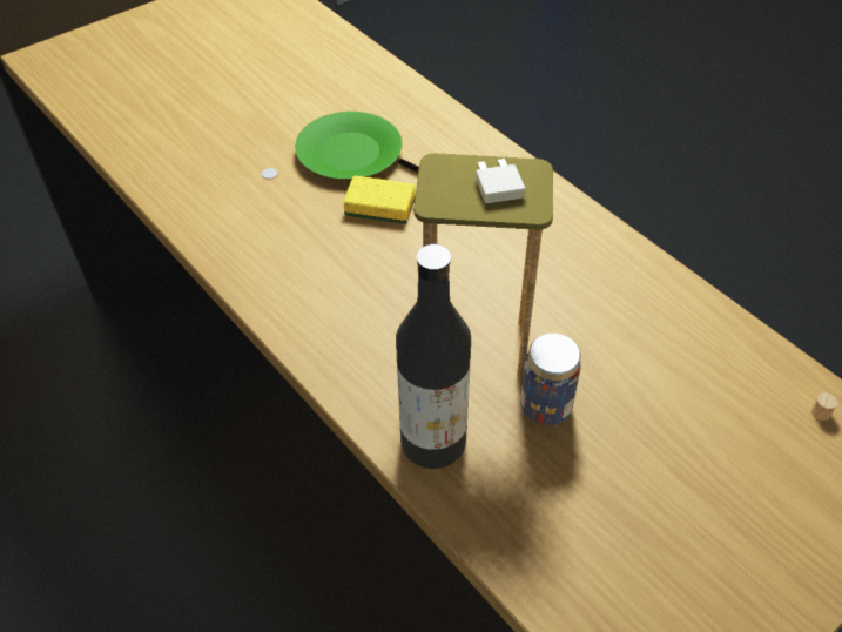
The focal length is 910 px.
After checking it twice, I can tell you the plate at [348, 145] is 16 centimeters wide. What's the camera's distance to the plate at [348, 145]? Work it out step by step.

Actual size ≈ 16.0 cm (from the question)
Edge pixels: (295, 145), (402, 145)
Size in the image = 402 - 295 = 107 px
Distance from the camera = focal length * actual size / size in the image = 910 * 16.0 / 107 = 136.1 cm
